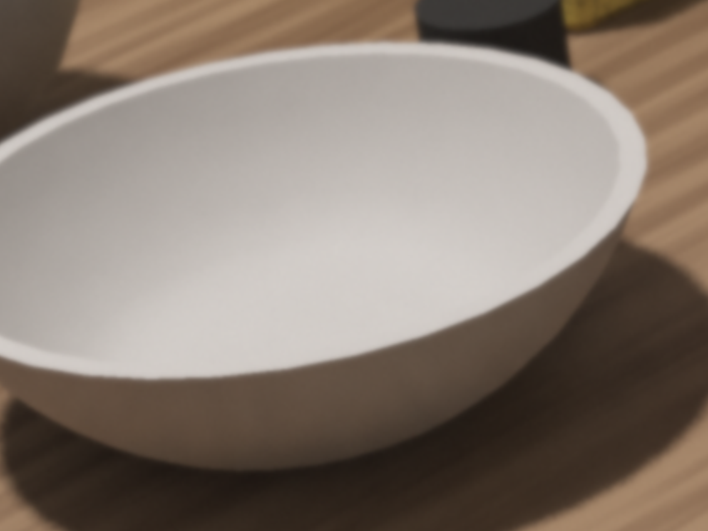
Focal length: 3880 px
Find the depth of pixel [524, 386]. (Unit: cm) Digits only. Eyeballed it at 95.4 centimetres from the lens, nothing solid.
45.2

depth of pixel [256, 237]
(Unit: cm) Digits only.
48.2

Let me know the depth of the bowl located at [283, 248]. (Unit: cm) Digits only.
48.1

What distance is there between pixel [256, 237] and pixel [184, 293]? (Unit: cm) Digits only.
1.3

